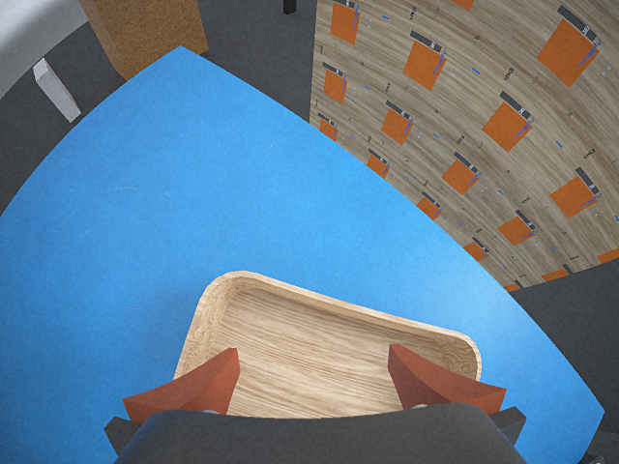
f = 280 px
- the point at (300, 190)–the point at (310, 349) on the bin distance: 12.2 cm
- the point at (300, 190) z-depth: 22.3 cm
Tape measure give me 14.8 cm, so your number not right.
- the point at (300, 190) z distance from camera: 14.8 cm
